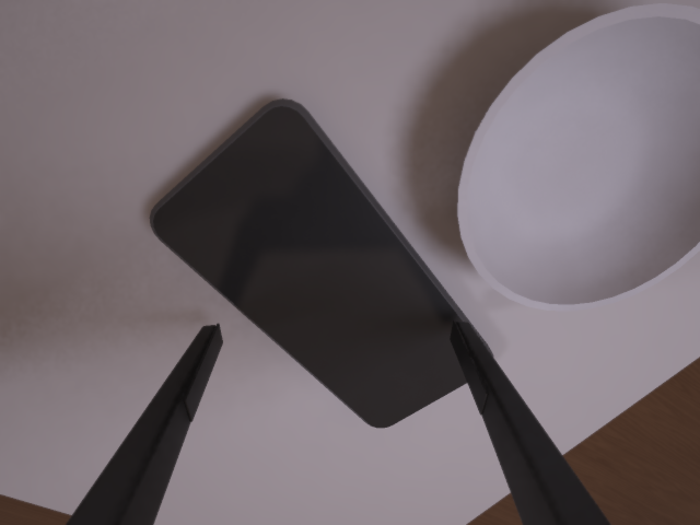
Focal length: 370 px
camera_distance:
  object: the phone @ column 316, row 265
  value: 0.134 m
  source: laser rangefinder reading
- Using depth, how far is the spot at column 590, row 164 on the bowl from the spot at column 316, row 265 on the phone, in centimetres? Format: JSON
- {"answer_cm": 10.2}
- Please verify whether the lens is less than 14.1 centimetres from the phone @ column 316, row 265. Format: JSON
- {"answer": true}
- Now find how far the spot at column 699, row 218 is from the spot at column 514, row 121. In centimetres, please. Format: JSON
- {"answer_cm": 6.9}
